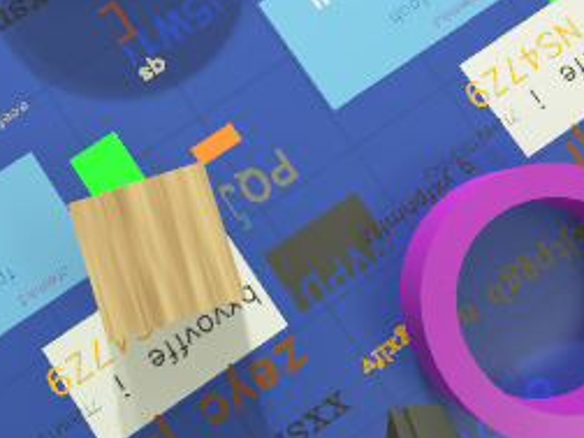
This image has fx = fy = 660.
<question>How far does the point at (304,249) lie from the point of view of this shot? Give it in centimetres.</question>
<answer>26.7 cm or so.</answer>
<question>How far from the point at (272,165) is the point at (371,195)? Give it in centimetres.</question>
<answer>Roughly 4.1 cm in a straight line.</answer>
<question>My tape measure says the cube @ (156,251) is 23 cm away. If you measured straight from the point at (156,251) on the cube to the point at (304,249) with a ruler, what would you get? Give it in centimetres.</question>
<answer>7.8 cm</answer>
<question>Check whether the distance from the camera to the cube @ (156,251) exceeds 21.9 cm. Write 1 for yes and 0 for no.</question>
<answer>1</answer>
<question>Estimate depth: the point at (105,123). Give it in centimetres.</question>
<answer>27.7 cm.</answer>
